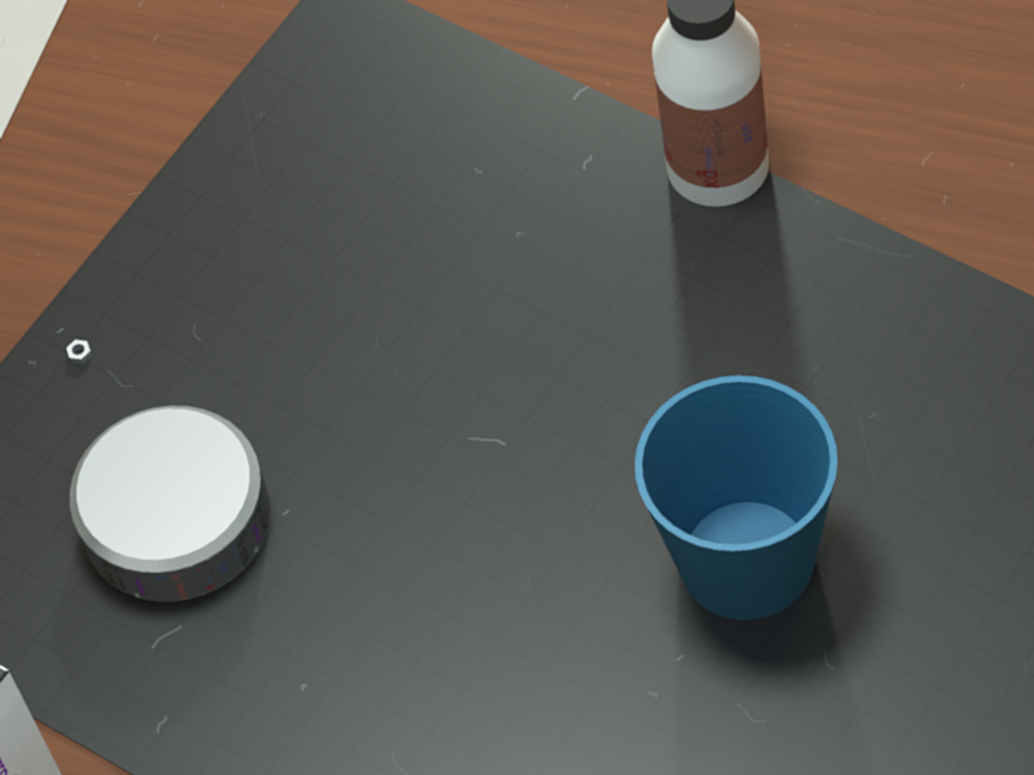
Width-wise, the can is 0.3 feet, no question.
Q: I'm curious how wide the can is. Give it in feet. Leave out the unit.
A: 0.3
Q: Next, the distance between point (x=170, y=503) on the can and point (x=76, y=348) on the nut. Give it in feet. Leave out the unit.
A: 0.4
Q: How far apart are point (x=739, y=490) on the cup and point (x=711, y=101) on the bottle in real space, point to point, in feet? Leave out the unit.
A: 0.6
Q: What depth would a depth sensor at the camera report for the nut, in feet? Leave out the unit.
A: 5.9
